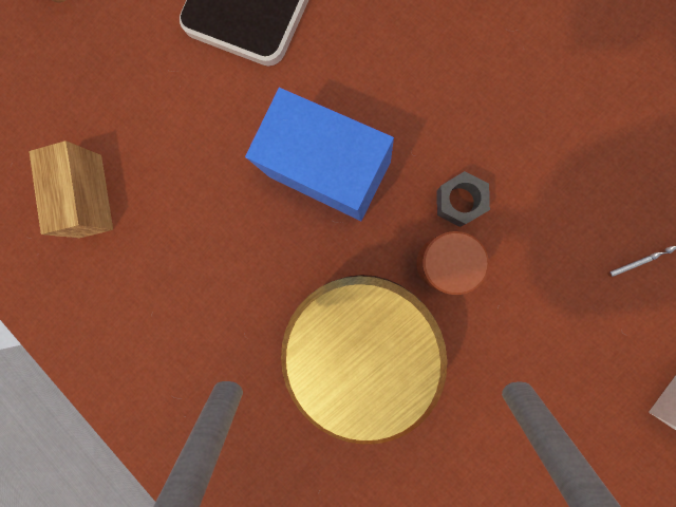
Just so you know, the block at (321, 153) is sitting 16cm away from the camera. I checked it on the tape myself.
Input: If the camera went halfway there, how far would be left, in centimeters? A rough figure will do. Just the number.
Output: 8
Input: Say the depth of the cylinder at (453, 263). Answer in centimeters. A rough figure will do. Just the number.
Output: 16
